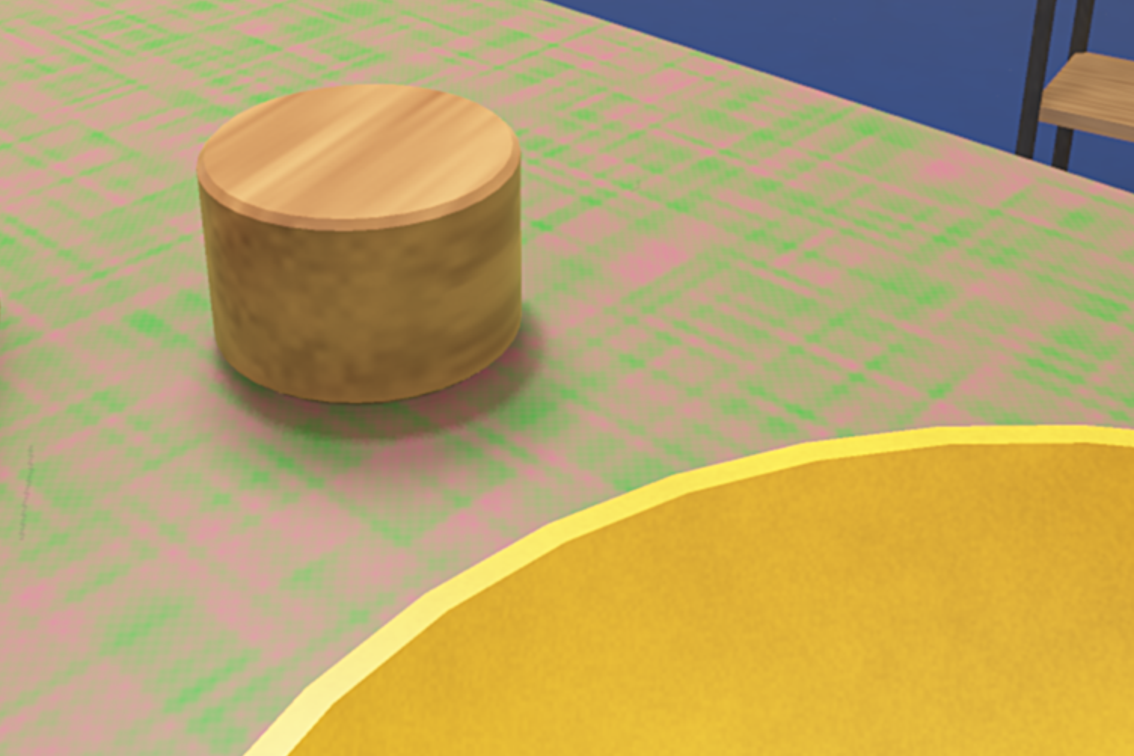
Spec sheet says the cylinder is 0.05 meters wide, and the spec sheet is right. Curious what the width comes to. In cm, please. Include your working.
Real size = 5.0 cm (given)
There's nothing to calculate: the width is 5.0 cm.
